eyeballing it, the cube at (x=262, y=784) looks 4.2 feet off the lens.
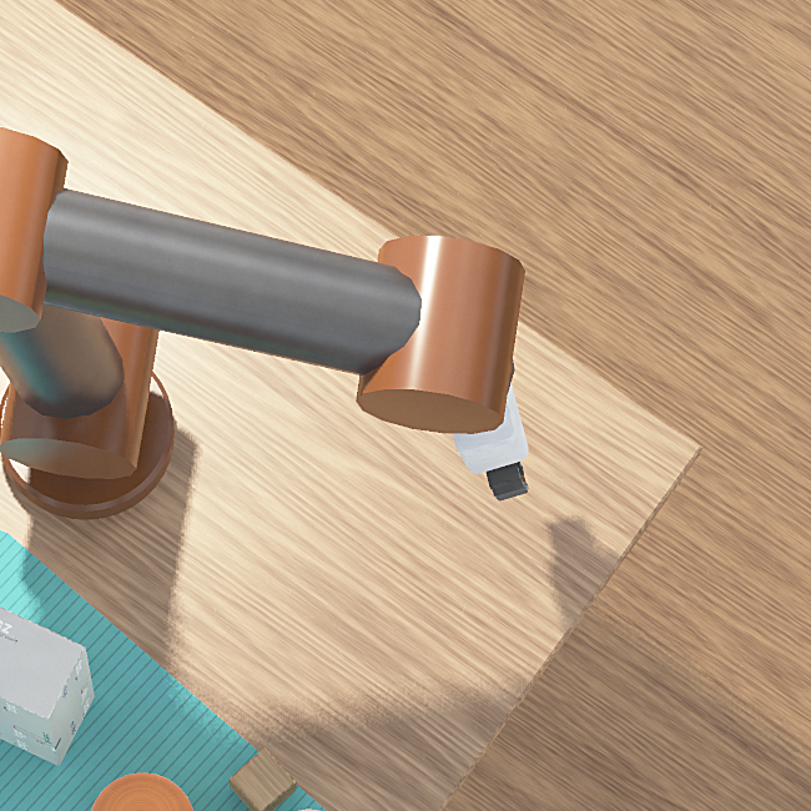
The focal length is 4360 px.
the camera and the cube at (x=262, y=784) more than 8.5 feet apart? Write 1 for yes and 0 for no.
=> 1
